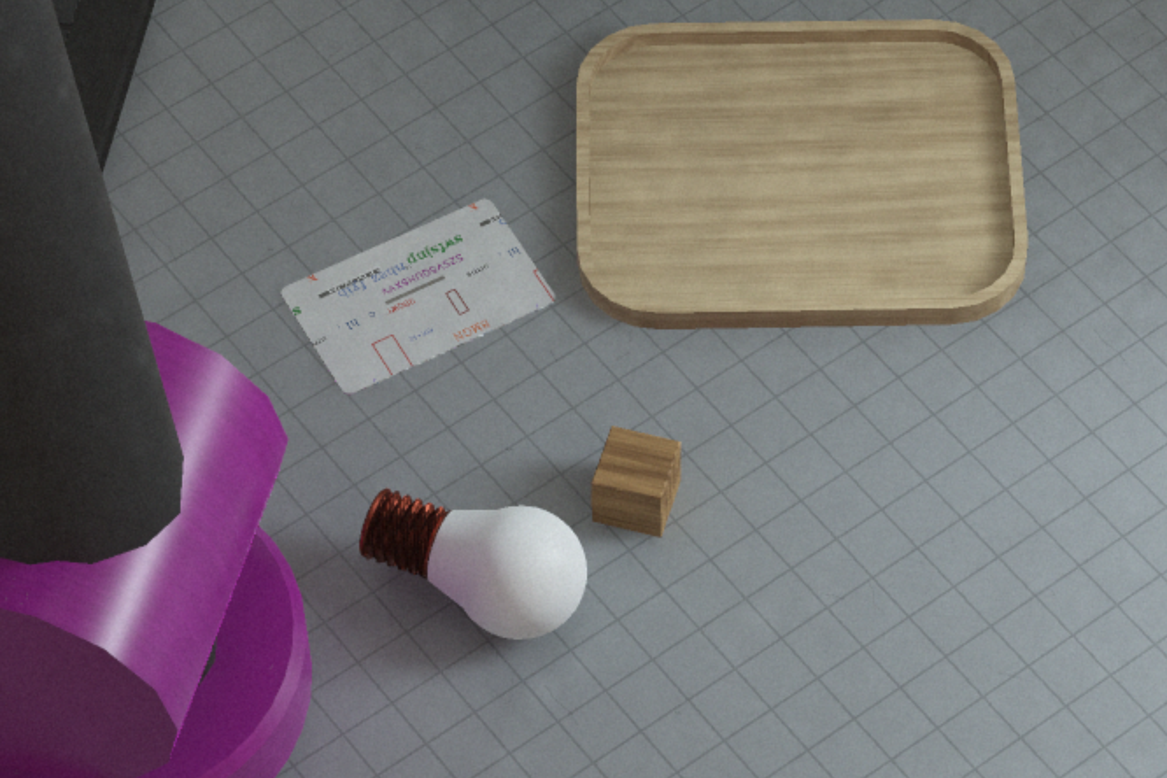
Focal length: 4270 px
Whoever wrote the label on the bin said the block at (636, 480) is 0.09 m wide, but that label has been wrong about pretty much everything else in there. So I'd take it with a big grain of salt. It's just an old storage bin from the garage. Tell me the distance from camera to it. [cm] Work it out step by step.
Physical span ~ 2.9 cm
Opposite edges: (595, 471), (675, 490)
Apparent span = sqrt((675 - 595)**2 + (490 - 471)**2) = 82 px
Depth = focal length * physical span / apparent span = 4270 * 2.9 / 82 = 151.0 cm
